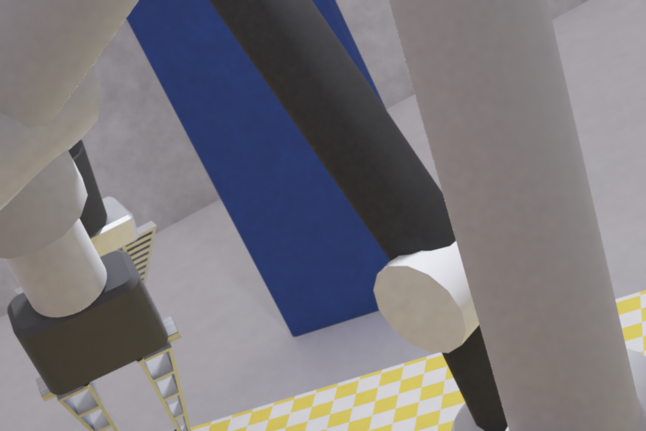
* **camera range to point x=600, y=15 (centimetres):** 391
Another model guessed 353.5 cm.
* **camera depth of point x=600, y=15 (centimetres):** 391
